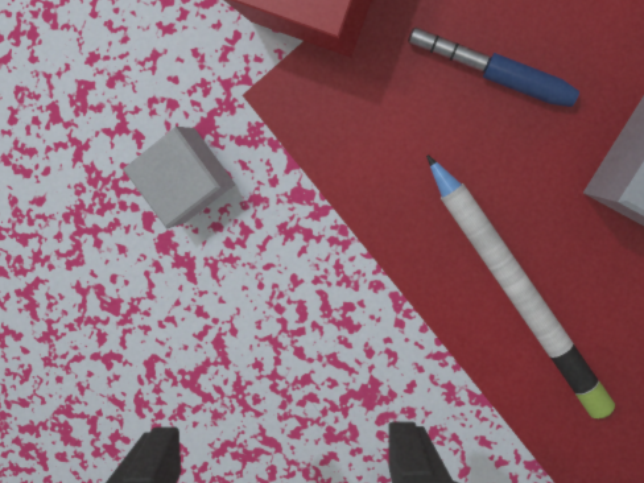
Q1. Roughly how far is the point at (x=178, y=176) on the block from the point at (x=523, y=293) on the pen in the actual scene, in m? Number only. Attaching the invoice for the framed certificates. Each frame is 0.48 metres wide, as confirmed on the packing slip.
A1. 0.132

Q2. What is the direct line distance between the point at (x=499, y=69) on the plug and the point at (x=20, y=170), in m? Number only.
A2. 0.195

